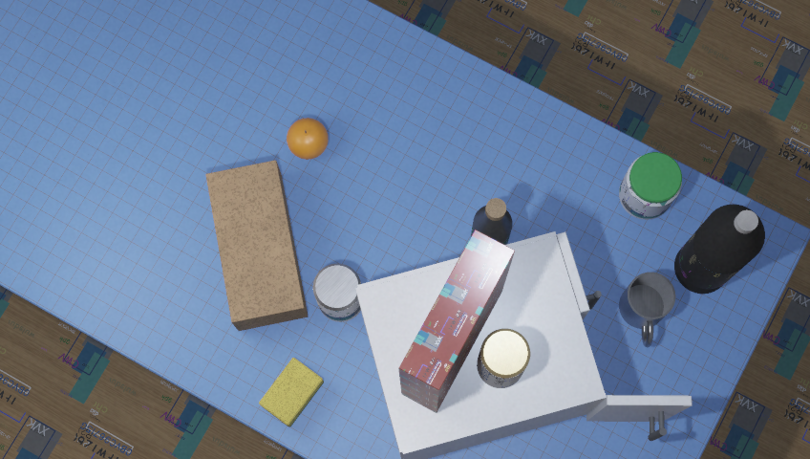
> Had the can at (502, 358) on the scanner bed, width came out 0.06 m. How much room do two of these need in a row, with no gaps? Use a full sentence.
Going by the figure you gave, it's 0.12 m.
